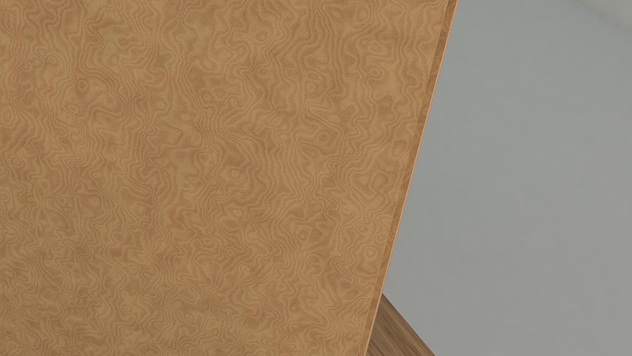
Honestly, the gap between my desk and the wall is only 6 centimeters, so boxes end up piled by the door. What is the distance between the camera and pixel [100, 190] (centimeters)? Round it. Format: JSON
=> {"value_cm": 56}
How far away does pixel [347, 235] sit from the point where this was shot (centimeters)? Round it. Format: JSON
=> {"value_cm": 54}
